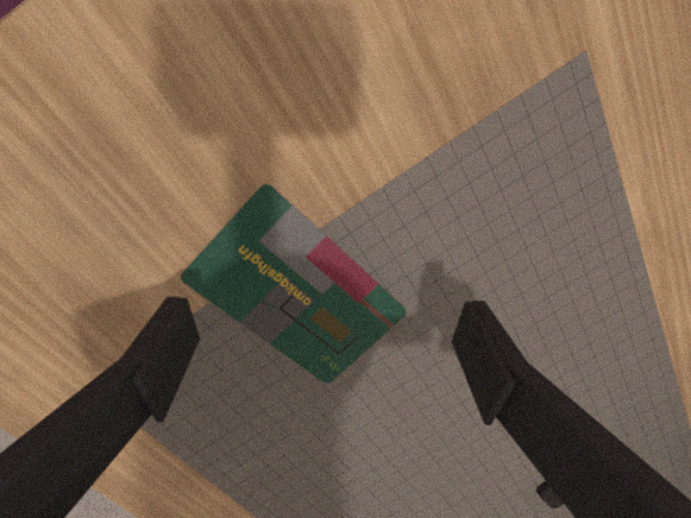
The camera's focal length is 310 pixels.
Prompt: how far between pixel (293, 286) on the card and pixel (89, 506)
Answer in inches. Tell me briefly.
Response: Roughly 66.1 inches in a straight line.

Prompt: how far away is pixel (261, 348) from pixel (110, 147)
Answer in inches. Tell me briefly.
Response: About 3.9 inches apart.

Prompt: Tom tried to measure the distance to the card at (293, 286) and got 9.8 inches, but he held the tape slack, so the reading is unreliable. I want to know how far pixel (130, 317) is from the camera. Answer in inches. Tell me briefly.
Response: Its depth is about 5 inches.

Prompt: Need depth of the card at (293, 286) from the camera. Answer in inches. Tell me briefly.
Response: 5.2 inches, roughly.

